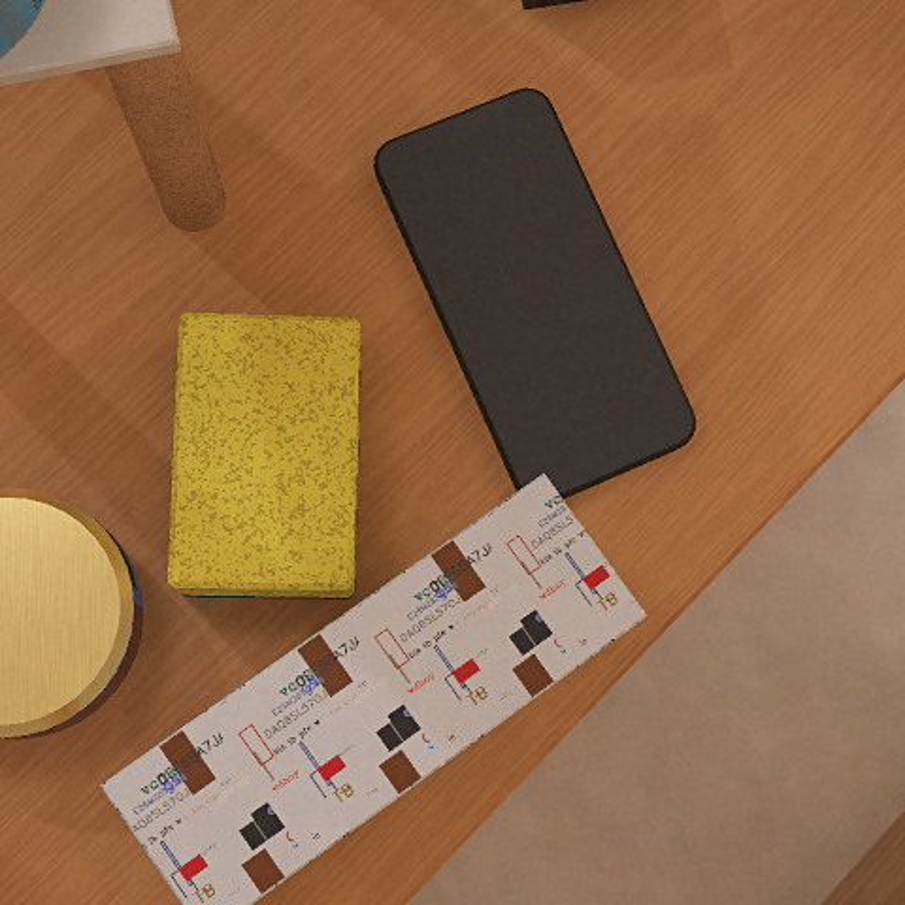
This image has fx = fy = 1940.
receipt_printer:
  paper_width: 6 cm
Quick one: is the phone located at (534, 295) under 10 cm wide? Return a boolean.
true
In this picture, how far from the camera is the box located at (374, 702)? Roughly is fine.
61 cm.
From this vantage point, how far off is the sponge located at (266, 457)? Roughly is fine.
67 cm.
